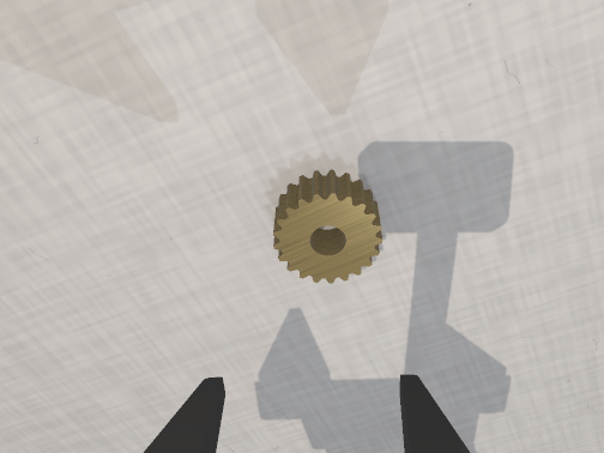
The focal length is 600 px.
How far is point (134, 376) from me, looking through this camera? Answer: 275 mm
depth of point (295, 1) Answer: 183 mm
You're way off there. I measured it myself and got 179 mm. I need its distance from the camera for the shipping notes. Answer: 179 mm
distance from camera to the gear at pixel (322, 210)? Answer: 199 mm
